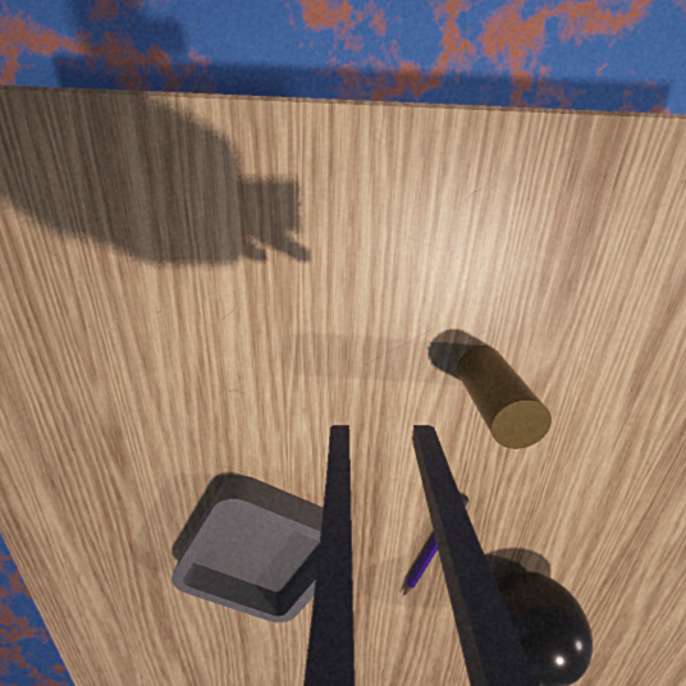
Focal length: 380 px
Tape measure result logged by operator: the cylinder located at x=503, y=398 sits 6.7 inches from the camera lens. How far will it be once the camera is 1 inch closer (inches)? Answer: 5.7 inches
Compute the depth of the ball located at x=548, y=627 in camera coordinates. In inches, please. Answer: 9.5 inches
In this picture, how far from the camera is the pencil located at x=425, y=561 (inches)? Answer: 11 inches
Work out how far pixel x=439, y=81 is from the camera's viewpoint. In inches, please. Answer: 28.7 inches
